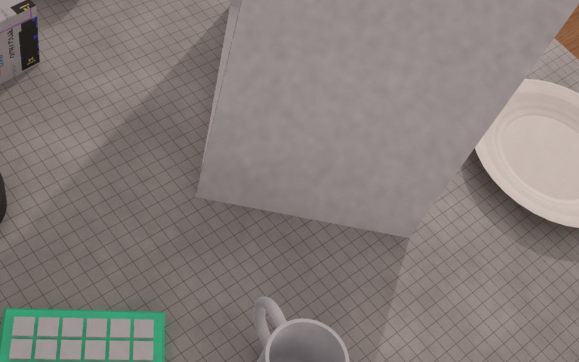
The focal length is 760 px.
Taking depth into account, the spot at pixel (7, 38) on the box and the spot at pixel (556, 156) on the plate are 23 inches apart.
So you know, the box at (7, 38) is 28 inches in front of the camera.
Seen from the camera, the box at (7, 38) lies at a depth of 28 inches.
